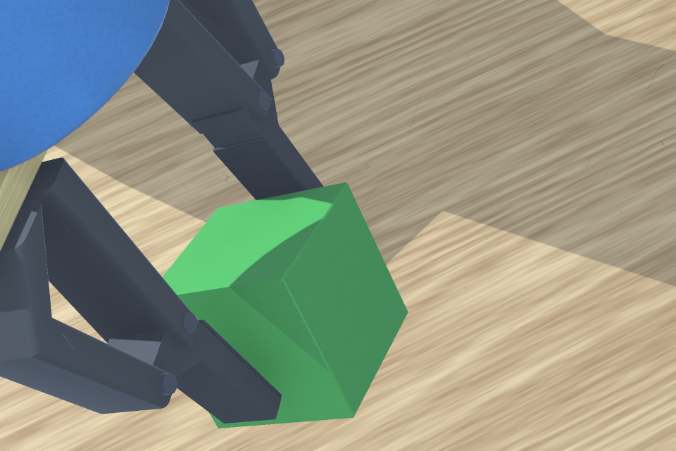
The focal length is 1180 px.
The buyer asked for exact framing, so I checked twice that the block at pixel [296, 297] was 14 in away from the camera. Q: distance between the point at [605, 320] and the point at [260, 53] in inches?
8.6 in
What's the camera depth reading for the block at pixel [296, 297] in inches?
14 in
